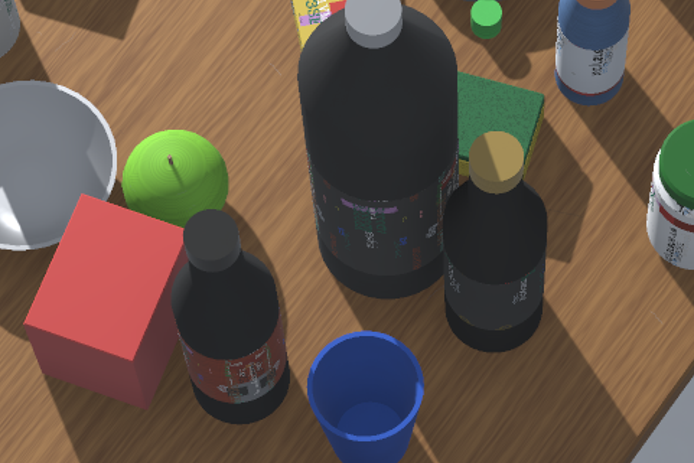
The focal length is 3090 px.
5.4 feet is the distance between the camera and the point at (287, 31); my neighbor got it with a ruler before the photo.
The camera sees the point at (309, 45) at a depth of 4.7 feet.
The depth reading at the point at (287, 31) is 5.4 feet.
